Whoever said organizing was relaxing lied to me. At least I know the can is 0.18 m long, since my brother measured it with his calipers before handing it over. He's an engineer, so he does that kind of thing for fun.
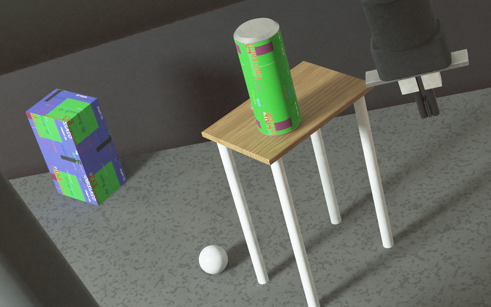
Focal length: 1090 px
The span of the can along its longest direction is 0.18 m.
